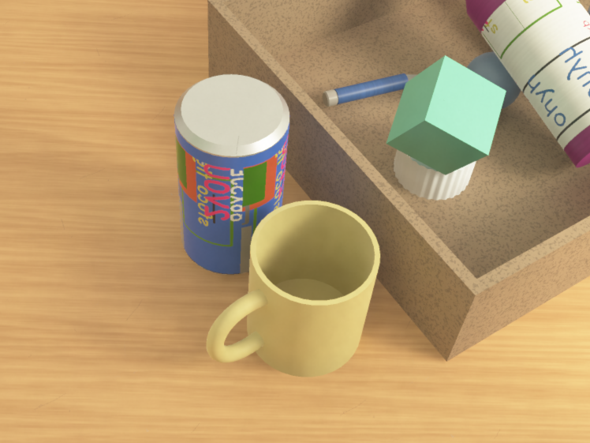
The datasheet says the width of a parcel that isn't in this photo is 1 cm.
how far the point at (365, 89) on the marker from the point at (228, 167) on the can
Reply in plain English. The straight-line distance between the point at (365, 89) on the marker and the point at (228, 167) on the can is 22.2 cm.
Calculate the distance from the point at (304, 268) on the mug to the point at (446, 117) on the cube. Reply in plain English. The Euclidean distance from the point at (304, 268) on the mug to the point at (446, 117) on the cube measures 13.2 cm.
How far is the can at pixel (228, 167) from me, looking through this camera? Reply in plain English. Along the camera's viewing axis, the can at pixel (228, 167) is 46.2 cm out.
